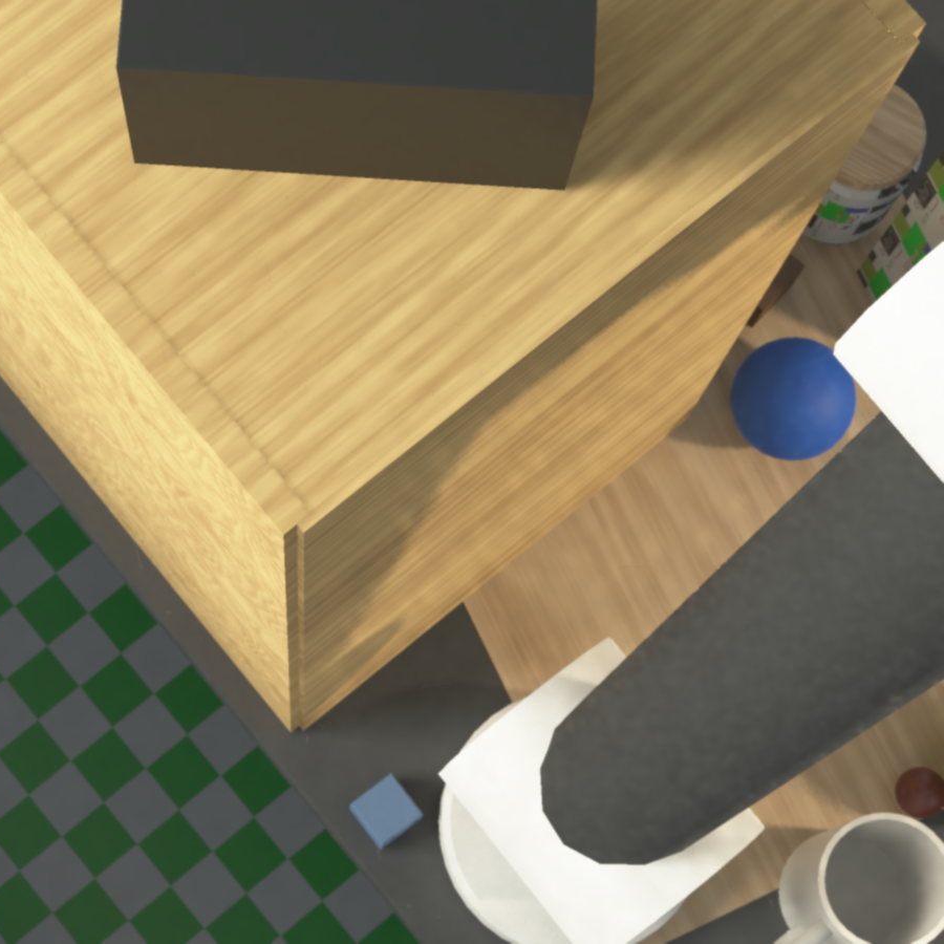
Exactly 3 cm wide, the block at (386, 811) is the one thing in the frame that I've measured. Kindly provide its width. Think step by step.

Real span = 3.0 cm (from the question)
There's nothing to calculate: the width is 3.0 cm.
